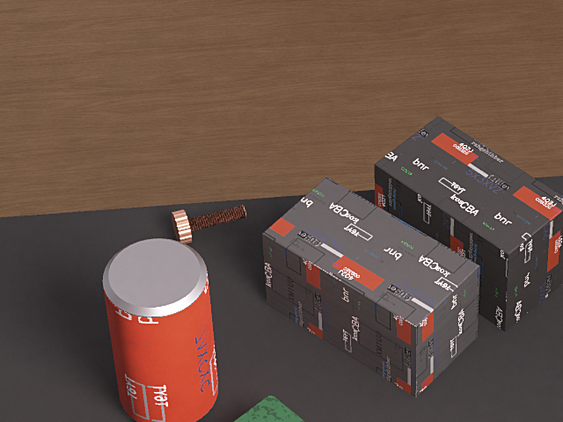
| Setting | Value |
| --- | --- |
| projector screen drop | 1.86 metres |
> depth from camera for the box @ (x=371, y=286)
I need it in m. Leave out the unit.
1.48
